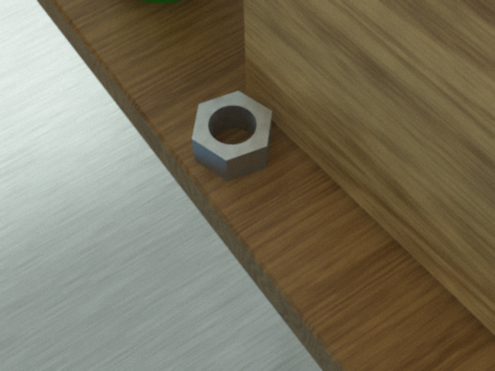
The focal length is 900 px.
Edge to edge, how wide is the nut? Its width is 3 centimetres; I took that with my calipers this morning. 3 centimetres.
